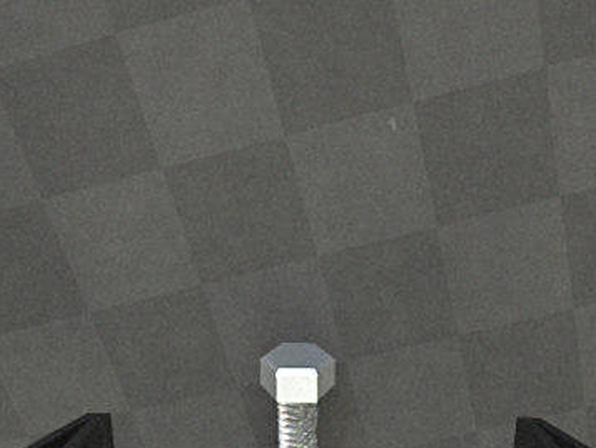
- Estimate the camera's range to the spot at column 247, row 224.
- It's roughly 105 millimeters from the lens.
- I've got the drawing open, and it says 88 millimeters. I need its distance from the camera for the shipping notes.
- The stated value is 88 millimeters.
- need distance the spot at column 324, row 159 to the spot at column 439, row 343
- Straight line: 37 millimeters.
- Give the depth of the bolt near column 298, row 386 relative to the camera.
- The depth is 83 millimeters.
